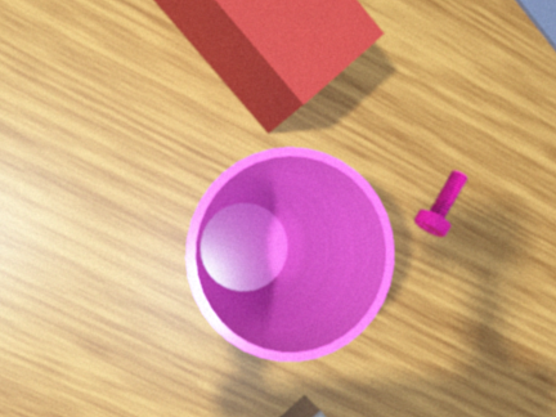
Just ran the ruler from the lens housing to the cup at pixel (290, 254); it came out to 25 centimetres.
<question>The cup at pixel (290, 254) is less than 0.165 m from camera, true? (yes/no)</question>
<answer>no</answer>
